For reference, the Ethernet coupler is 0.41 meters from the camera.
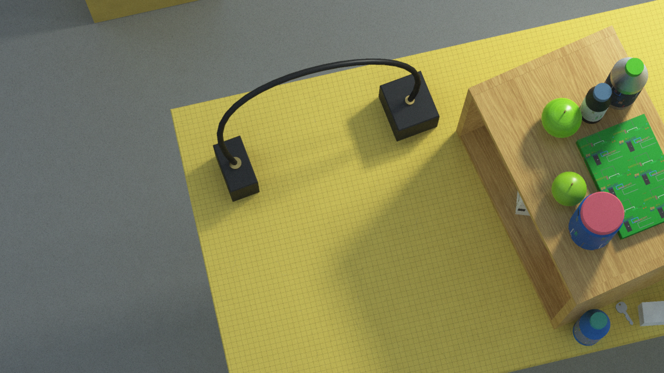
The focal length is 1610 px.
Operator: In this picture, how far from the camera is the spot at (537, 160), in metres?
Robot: 2.82 meters
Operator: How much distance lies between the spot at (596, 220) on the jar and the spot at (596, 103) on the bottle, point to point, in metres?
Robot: 0.21 meters
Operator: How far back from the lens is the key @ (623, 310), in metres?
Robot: 3.03 meters
